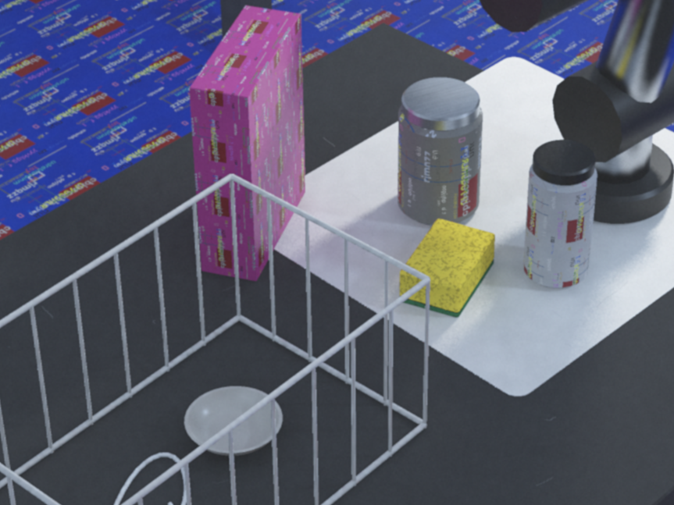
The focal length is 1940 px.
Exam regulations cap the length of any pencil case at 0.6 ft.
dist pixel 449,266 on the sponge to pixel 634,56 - 0.9 ft
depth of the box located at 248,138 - 6 ft
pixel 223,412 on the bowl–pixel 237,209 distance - 0.7 ft
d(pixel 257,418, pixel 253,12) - 1.4 ft
